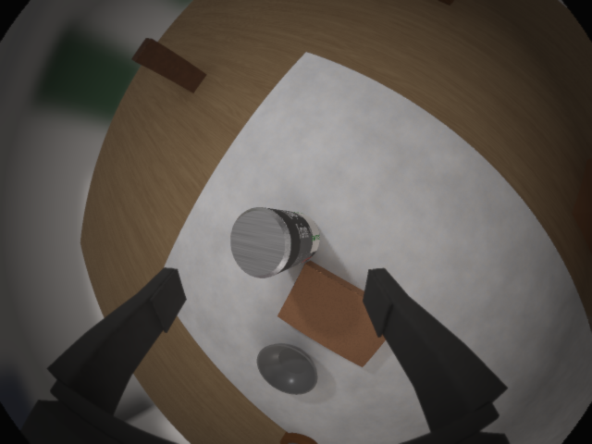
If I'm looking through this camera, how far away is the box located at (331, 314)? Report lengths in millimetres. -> 270 millimetres or so.
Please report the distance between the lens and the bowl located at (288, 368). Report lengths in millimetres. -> 315 millimetres, roughly.
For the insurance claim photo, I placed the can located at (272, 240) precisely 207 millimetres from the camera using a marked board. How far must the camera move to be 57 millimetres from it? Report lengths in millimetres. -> That comes to 150 millimetres.
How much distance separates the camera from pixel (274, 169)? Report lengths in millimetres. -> The camera is 331 millimetres from pixel (274, 169).
